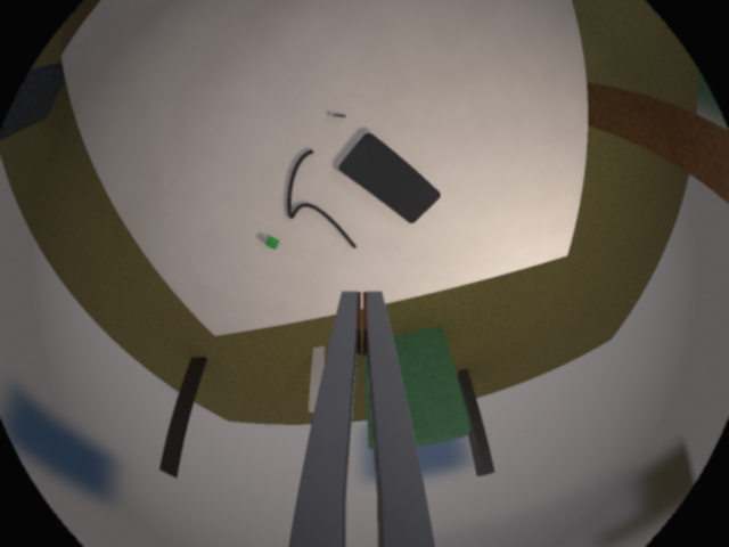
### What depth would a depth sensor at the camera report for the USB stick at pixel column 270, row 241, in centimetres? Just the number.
38.5

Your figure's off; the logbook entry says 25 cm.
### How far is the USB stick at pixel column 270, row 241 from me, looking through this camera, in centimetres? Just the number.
25

